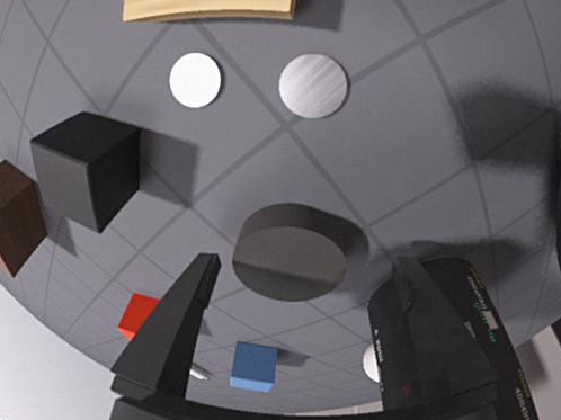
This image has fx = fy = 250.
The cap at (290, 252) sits 0.1 m from the camera.
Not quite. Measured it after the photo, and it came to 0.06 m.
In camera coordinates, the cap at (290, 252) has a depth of 0.06 m.
